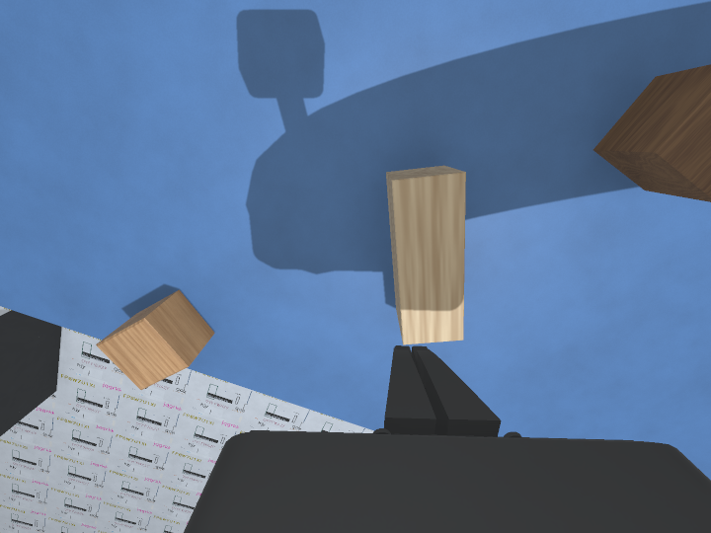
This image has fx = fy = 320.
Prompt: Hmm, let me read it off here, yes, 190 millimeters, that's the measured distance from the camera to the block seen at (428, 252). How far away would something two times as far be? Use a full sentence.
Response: That would be 380 millimeters.

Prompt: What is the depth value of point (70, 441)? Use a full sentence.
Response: The camera sees point (70, 441) at a depth of 1566 millimeters.

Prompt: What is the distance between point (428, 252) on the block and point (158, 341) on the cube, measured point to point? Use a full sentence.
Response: The direct distance between point (428, 252) on the block and point (158, 341) on the cube works out to 195 millimeters.

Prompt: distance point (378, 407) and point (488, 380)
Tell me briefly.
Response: Straight-line distance, point (378, 407) to point (488, 380): 104 millimeters.

